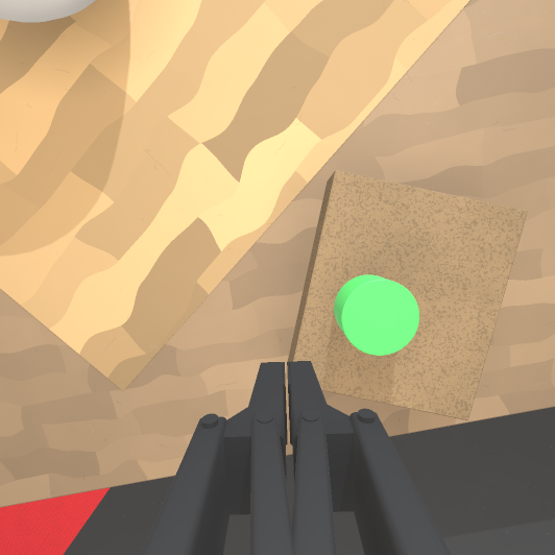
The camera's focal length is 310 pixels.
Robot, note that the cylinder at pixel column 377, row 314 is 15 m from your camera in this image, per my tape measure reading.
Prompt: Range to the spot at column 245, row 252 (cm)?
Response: 20.4 cm or so.

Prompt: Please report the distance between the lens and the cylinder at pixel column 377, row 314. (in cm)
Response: I think there's been a mix-up: it looks like 15 cm, not 15 m.

